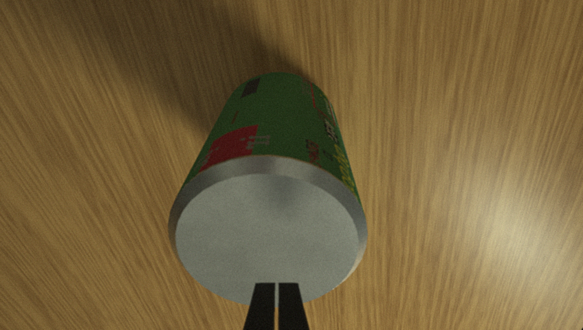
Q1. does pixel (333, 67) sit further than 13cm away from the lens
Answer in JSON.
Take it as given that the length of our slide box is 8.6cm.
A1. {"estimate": true}

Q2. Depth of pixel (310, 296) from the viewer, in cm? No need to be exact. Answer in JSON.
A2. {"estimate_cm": 13}

